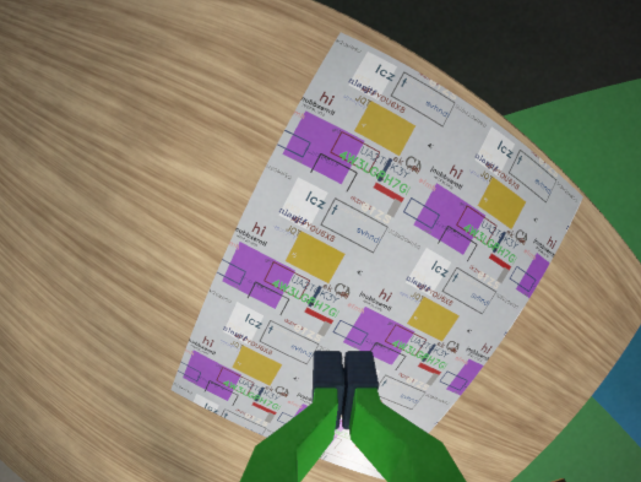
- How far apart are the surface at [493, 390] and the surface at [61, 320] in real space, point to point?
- 38.2 centimetres
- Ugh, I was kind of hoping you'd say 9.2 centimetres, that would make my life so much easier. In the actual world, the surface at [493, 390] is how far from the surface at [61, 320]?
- 38.2 centimetres
